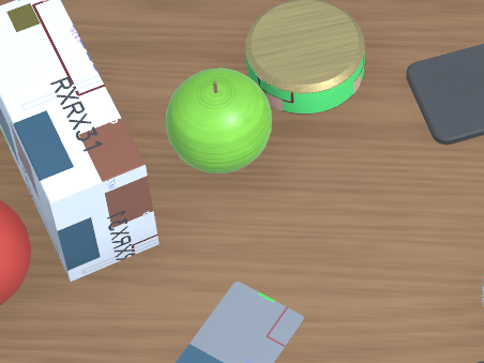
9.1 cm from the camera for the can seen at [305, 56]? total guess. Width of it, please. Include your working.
Depth ≈ 114.9 cm
Endpoints: (246, 57), (363, 57)
Apparent size = 363 - 246 = 117 px
Focal length ≈ 1620 px
Physical size = depth · apparent size / focal length = 114.9 · 117 / 1620 = 8.3 cm
